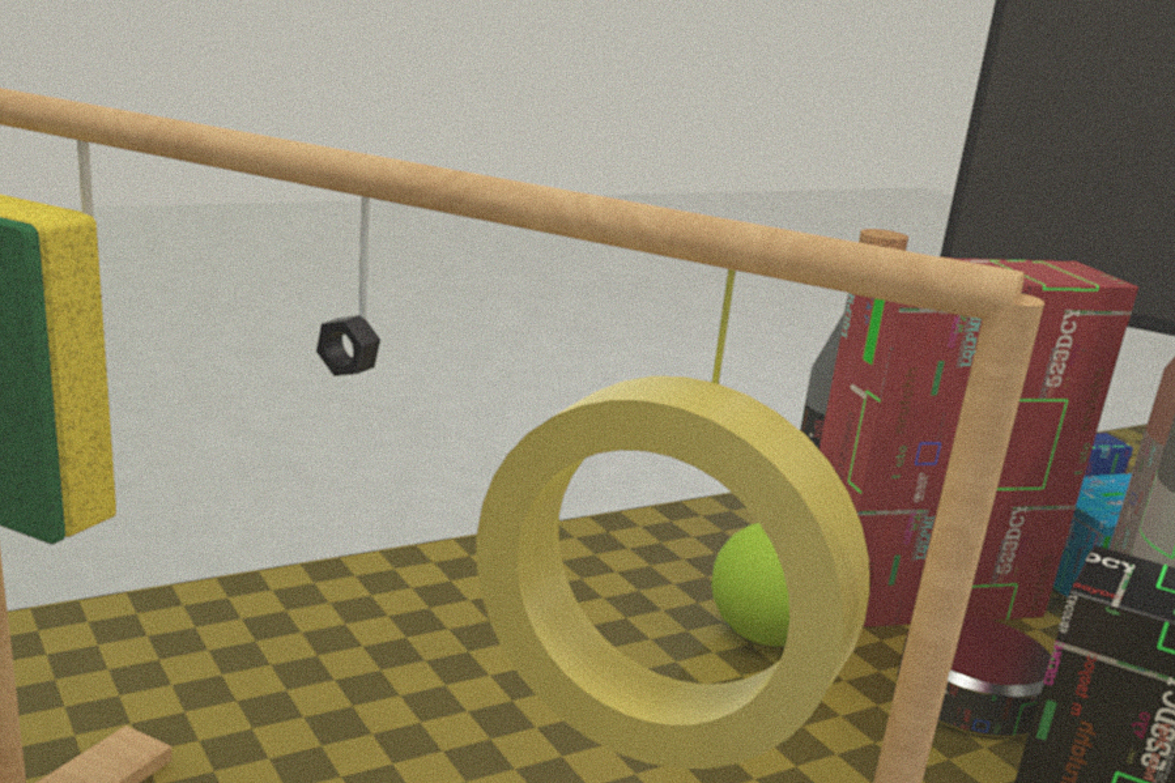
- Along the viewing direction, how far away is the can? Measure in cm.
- The depth at the can is 67.8 centimetres.
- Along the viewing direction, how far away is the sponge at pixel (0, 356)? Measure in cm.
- The distance between the lens and the sponge at pixel (0, 356) is 40.5 centimetres.
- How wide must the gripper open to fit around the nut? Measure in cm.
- Edge to edge, the nut spans 2 centimetres.
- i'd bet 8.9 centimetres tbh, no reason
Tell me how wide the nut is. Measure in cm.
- The nut has a width of 2 centimetres.
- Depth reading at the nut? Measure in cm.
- The distance from the camera to the nut is 35.7 centimetres.
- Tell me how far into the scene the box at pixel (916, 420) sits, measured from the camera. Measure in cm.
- The camera sees the box at pixel (916, 420) at a depth of 73.6 centimetres.
